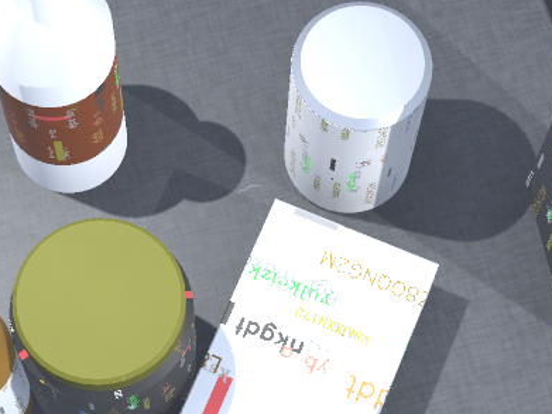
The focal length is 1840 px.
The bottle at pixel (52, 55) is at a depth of 0.817 metres.
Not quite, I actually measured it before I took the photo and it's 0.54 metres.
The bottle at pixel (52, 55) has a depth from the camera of 0.54 metres.
